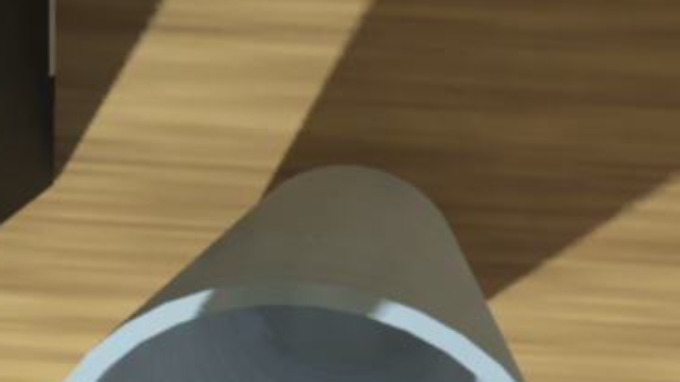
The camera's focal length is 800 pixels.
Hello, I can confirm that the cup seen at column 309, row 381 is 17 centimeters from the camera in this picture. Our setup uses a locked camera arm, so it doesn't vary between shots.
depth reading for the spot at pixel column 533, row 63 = 15.4 centimeters
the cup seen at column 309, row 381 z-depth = 17 centimeters
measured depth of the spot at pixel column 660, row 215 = 16.2 centimeters
